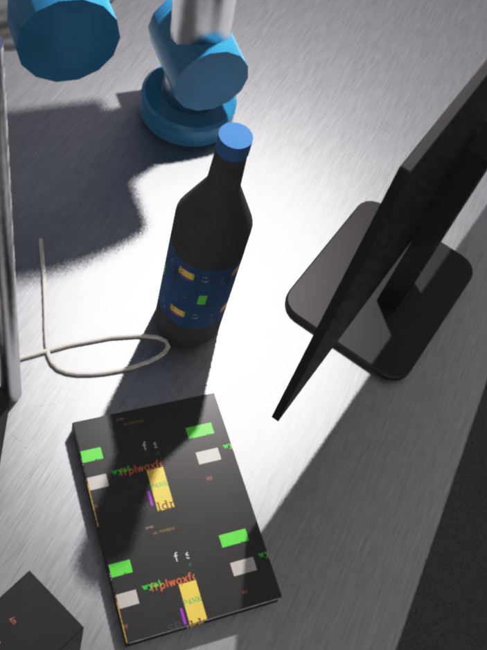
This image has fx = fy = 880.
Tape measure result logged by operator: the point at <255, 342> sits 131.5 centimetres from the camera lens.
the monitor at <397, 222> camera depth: 86.2 centimetres
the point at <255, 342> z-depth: 131.5 centimetres
